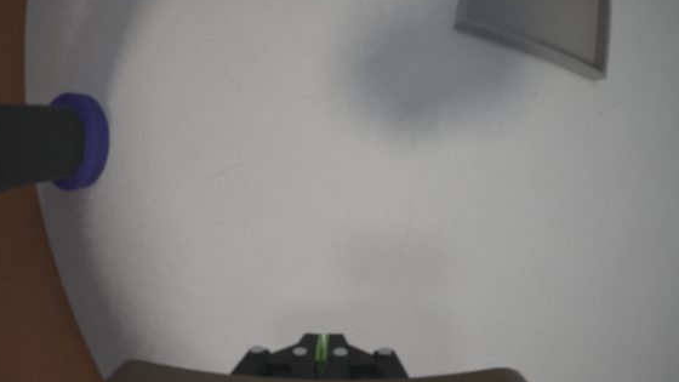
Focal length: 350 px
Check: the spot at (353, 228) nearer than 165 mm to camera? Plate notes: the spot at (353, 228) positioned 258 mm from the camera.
nope
